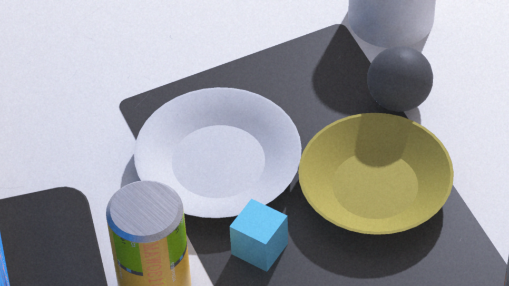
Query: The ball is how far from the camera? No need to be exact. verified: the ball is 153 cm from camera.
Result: 153 cm
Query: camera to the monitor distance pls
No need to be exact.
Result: 148 cm
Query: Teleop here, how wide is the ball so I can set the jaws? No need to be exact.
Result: 6 cm
